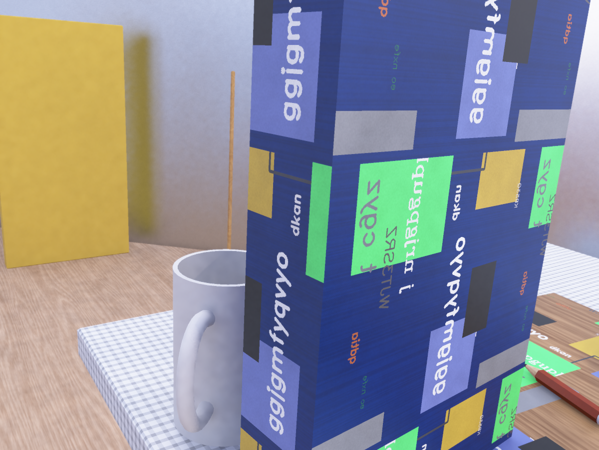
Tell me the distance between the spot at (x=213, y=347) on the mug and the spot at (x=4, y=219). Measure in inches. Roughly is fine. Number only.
98
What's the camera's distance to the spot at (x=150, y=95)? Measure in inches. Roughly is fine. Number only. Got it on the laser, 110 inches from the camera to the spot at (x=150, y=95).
110
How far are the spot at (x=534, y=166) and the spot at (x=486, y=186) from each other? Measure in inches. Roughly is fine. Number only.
2
